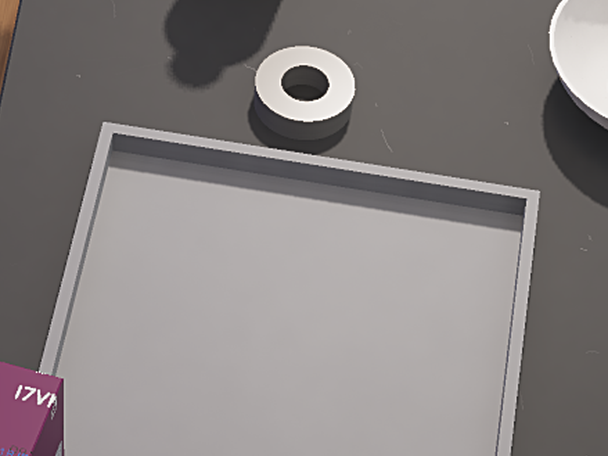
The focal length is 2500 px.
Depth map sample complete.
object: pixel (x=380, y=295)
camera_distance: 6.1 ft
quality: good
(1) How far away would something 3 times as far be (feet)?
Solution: 18.3 ft.
